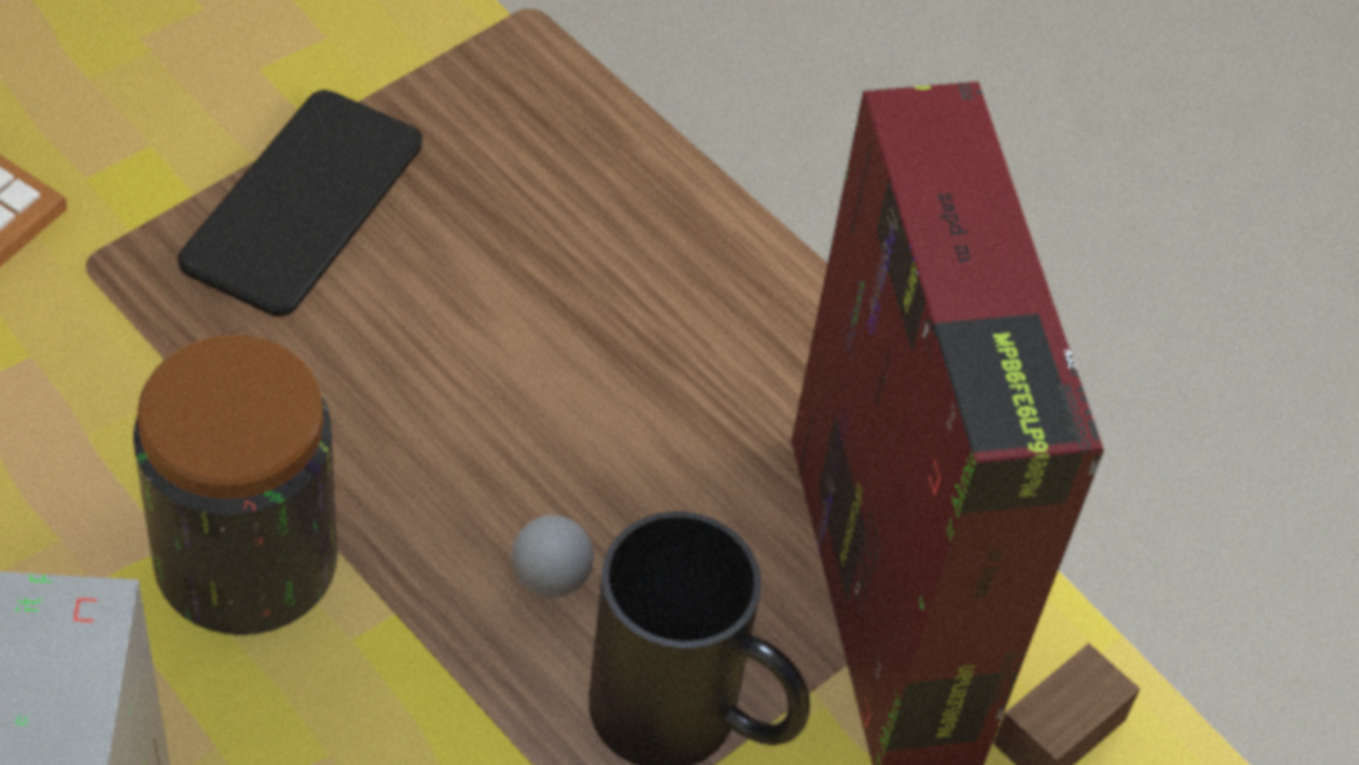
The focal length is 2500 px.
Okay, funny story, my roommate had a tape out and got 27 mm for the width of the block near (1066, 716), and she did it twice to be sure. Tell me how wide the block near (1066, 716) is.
27 mm
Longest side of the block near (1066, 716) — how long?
48 mm
